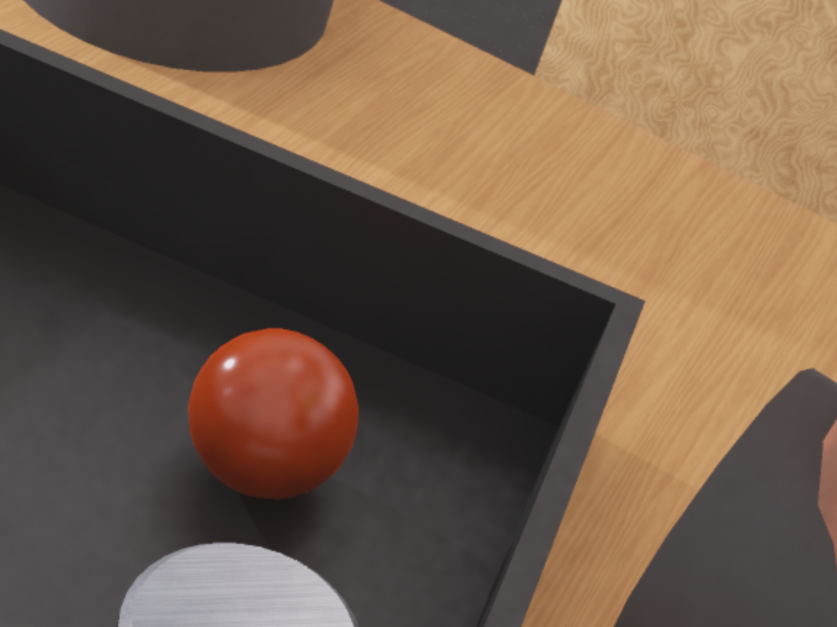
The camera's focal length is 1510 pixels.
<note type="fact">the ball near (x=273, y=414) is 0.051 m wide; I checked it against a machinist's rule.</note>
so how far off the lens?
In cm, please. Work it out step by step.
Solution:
Actual span = 5.1 cm, as given
Edges: (188, 414), (357, 414)
Span in pixels = 357 - 188 = 169 px
Distance from the camera = focal length · actual span / span in pixels = 1510 · 5.1 / 169 = 45.6 cm
